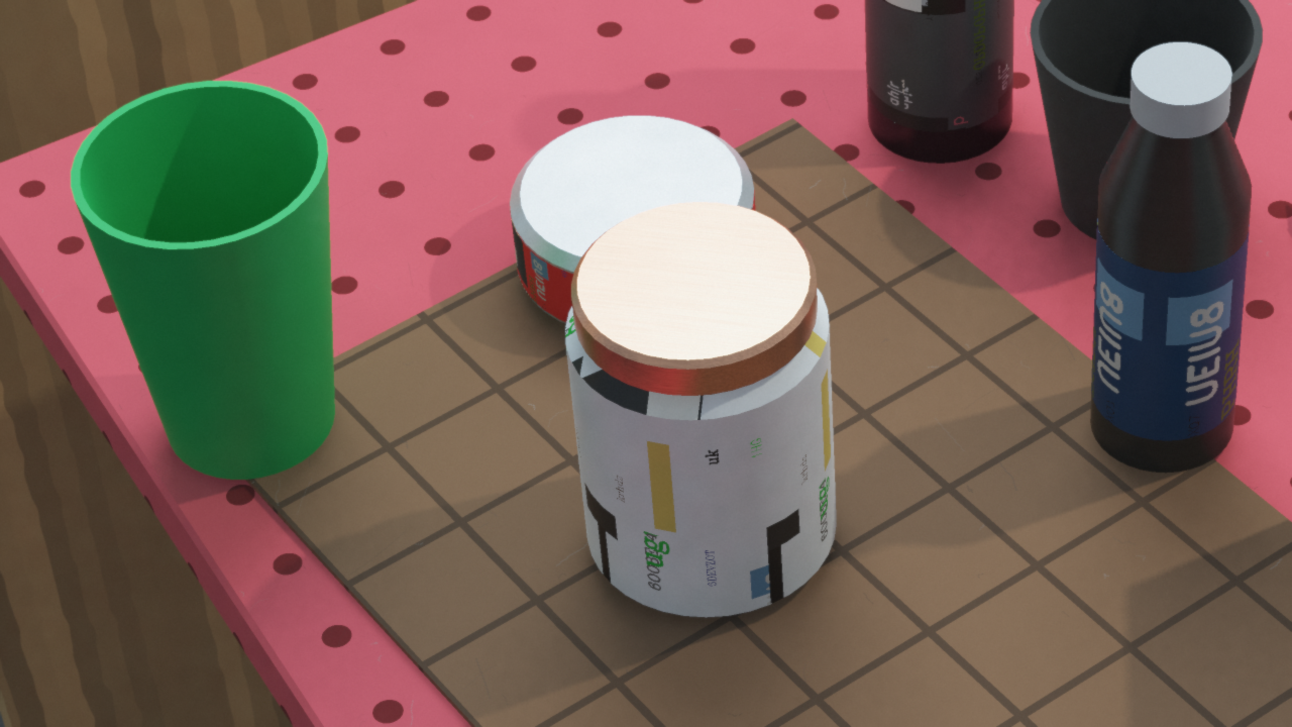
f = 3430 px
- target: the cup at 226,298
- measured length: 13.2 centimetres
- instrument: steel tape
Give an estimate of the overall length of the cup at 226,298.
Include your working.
Real span ≈ 13.2 cm (from the question)
No estimate is needed, so the answer is 13.2 cm.
